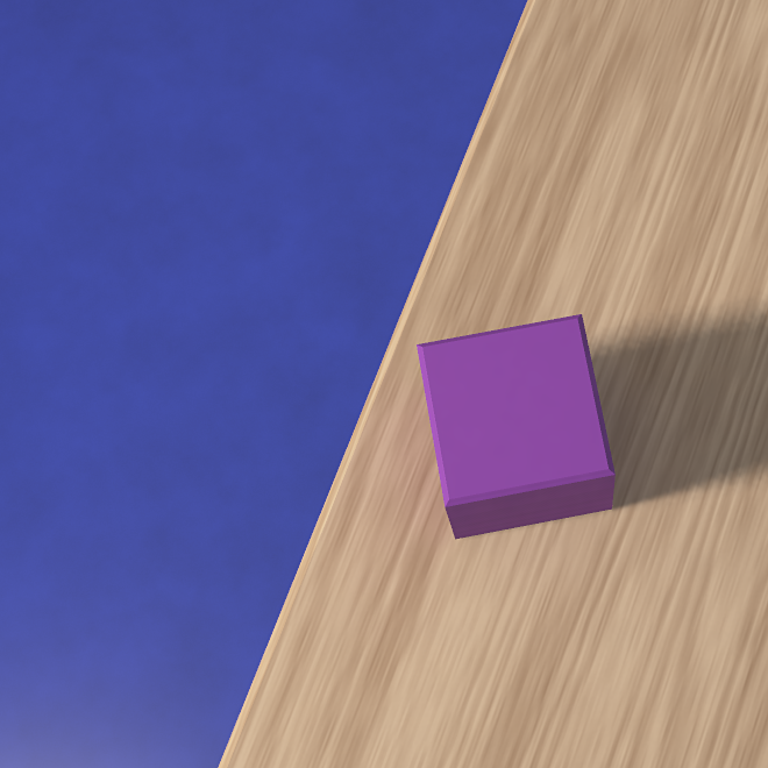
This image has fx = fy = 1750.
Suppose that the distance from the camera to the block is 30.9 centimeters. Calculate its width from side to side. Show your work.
Depth = 30.9 cm, as given
Edge pixels: (435, 442), (602, 410)
Size in the image = sqrt((602 - 435)^2 + (442 - 410)^2) = 170 px
True size = depth * size in the image / focal length = 30.9 * 170 / 1750 = 3.0 cm
